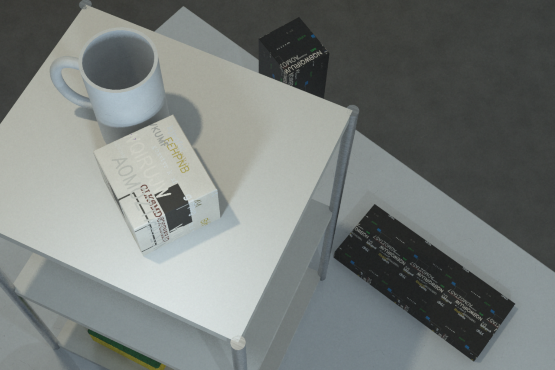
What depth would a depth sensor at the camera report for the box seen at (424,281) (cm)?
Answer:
118.1 cm.
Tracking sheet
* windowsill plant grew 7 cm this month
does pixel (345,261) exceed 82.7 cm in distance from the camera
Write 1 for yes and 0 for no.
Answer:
1
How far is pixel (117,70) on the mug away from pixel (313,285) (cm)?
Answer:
53.8 cm.
